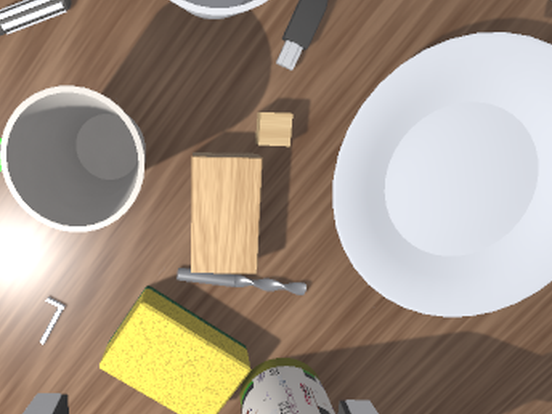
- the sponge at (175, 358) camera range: 36.4cm.
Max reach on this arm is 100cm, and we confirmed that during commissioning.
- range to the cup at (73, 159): 35.6cm.
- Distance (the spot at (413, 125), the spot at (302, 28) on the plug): 10.2cm.
